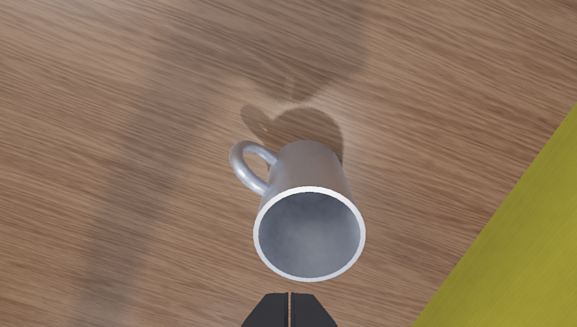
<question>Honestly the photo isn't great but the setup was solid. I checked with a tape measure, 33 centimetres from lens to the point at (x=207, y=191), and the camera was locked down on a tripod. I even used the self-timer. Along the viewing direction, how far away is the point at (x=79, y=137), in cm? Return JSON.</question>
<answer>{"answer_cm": 31.2}</answer>
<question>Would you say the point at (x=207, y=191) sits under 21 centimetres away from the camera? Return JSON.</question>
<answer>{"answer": false}</answer>
